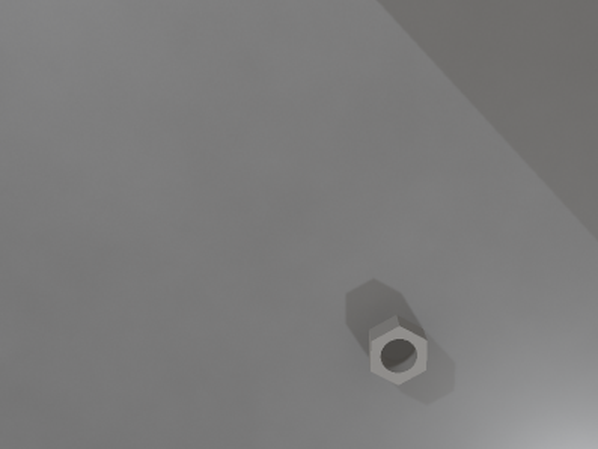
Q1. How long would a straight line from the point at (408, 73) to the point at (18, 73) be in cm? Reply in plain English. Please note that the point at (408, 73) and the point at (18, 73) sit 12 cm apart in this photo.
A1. The 3D distance between the point at (408, 73) and the point at (18, 73) comes to 12cm.

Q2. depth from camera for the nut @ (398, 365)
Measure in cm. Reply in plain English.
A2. The scene depth at the nut @ (398, 365) is 22cm.

